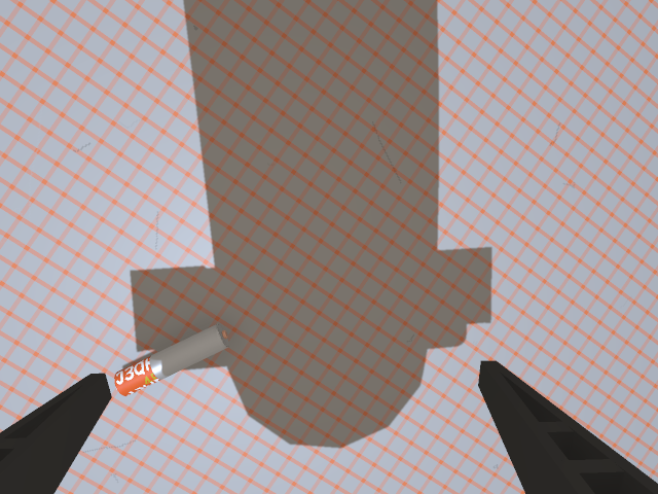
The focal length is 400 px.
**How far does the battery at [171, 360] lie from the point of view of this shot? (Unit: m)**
roughly 0.155 m

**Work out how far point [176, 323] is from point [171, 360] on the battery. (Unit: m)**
roughly 0.016 m

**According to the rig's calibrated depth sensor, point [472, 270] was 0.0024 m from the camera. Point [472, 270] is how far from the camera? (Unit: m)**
That 0.0024 m doesn't fit this picture. I'd estimate 0.176 m.

